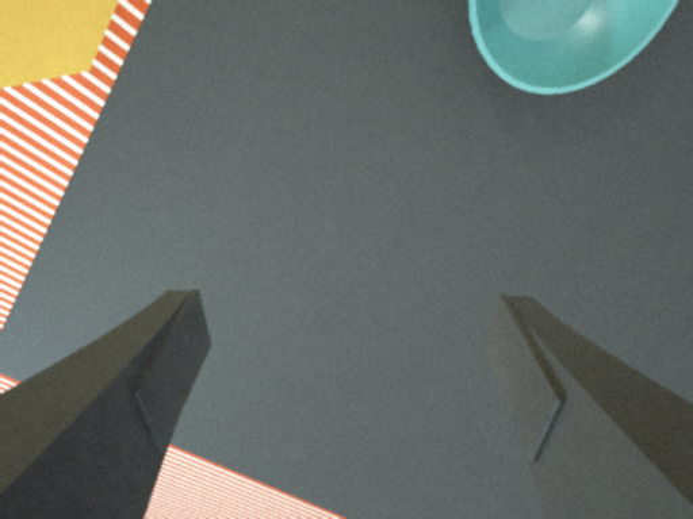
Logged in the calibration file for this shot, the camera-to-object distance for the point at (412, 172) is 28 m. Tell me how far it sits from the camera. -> I think there's been a mix-up: it looks like 28 centimeters, not 28 m.
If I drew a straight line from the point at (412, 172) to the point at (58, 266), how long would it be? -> Around 32 centimeters
